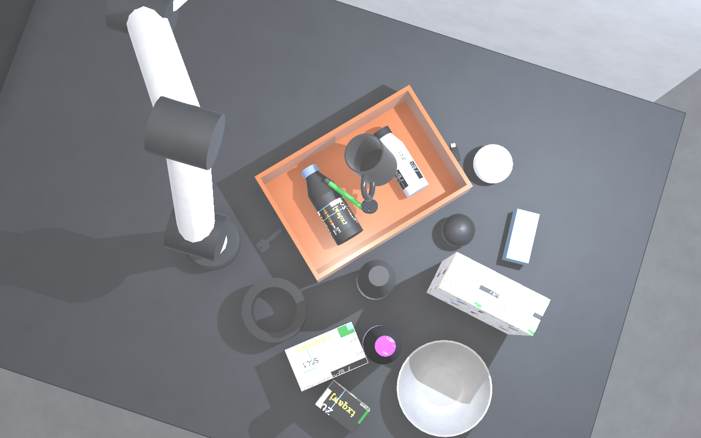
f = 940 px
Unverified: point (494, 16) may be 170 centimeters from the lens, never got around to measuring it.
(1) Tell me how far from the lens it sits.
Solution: 176.7 centimeters.
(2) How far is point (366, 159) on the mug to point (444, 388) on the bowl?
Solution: 40.9 centimeters.
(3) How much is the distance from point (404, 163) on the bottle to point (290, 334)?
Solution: 34.3 centimeters.
